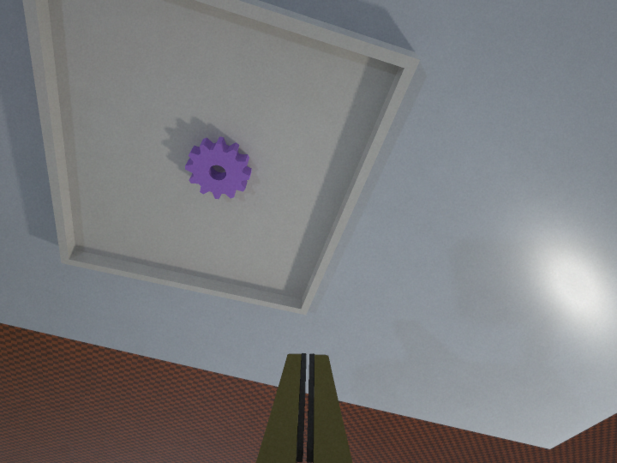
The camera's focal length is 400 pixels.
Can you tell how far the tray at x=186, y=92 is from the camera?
Around 180mm.

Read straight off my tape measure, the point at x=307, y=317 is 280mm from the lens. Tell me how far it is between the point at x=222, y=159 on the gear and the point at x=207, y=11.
Around 62mm.

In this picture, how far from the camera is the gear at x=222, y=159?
Around 191mm.

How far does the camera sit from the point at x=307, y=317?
280mm.

